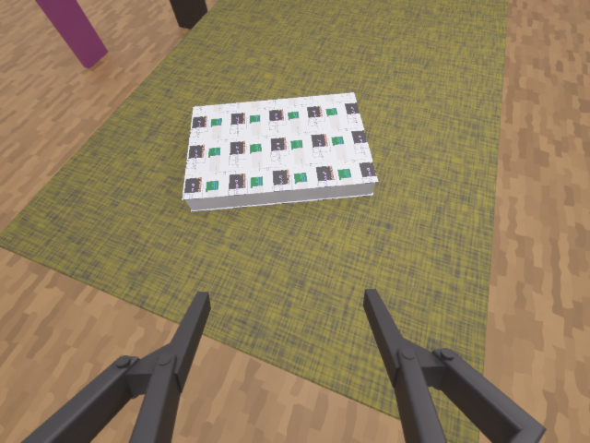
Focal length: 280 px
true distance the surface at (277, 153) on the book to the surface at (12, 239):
369 millimetres
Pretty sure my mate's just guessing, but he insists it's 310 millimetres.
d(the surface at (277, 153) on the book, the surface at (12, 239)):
369 millimetres
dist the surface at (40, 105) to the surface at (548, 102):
3065 millimetres
